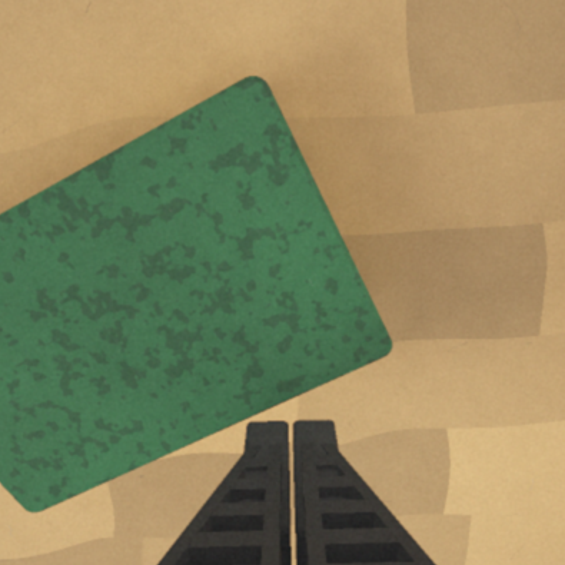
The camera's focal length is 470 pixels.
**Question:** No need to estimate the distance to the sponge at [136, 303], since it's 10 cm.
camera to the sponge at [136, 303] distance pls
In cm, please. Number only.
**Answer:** 10

